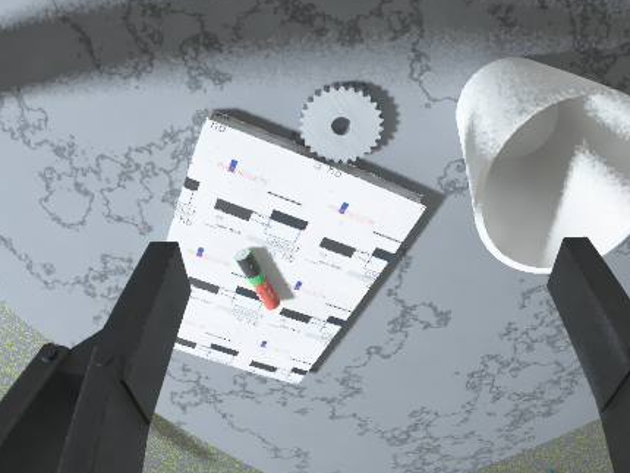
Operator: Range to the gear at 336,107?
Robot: about 22 cm
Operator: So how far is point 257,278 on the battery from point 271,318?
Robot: about 4.7 cm
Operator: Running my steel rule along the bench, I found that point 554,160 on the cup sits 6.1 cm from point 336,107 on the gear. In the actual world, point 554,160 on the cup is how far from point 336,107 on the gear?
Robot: 6.1 cm
